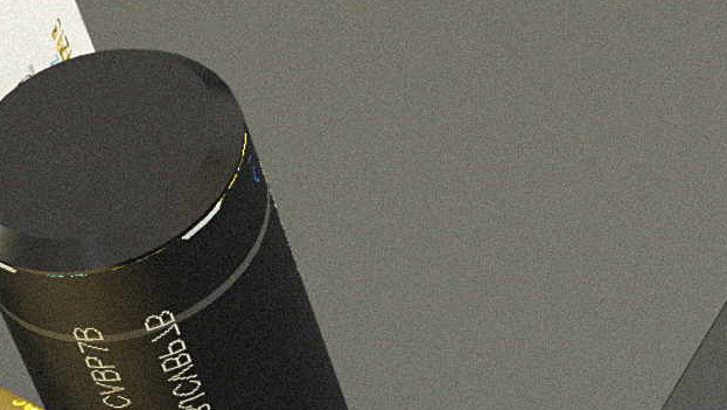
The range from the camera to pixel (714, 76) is 0.765 m.
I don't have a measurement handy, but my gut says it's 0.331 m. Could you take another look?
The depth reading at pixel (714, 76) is 0.765 m.
